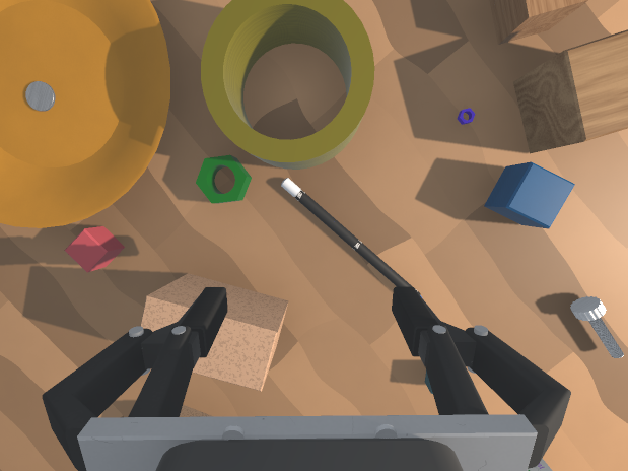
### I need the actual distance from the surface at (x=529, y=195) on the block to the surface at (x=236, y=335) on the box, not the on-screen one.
206 mm

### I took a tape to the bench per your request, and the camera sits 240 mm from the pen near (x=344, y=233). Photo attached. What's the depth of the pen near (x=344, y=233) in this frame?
240 mm

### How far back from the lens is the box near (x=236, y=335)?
196 mm

